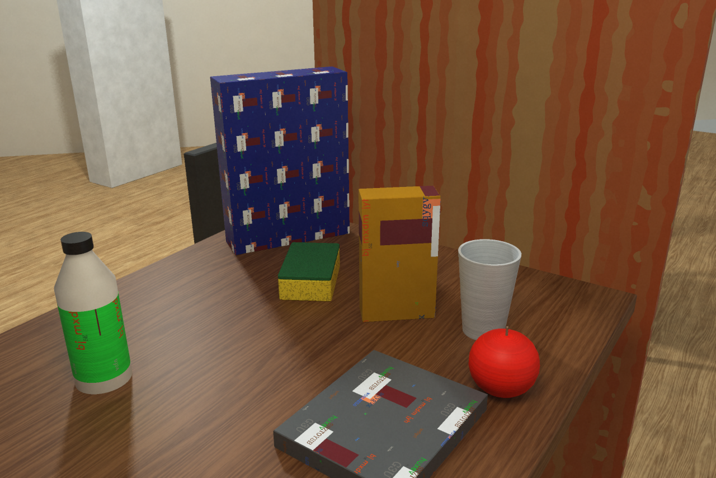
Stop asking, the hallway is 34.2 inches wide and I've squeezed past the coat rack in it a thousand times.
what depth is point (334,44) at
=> 48 inches.
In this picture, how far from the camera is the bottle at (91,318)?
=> The depth is 26.8 inches.
